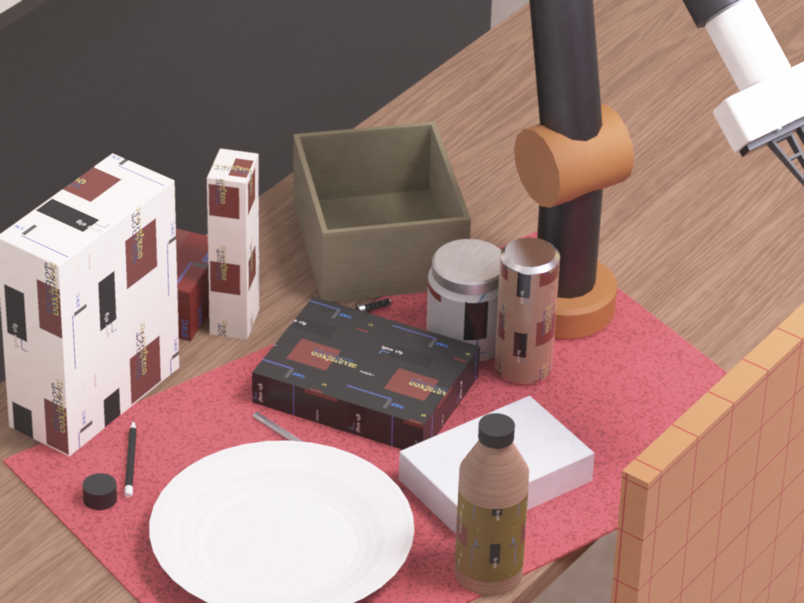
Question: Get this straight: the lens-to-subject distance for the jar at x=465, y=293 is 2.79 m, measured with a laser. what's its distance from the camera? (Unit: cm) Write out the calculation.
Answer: Distance from the camera = 279.0 cm (your figure)
So the depth is 279.0 cm.
